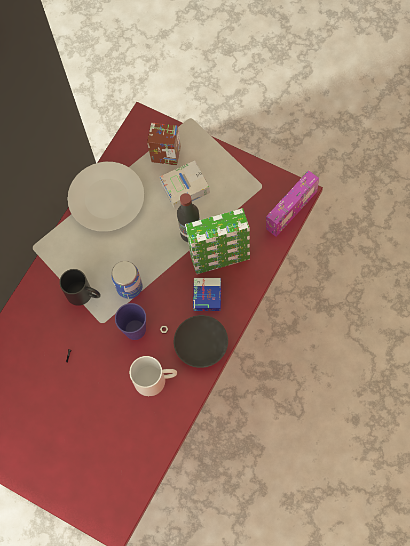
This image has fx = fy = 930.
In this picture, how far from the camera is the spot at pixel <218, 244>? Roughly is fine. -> ~2.4 metres
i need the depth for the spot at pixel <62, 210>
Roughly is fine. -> ~3.4 metres
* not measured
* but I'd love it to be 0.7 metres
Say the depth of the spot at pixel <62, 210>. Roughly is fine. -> ~3.4 metres
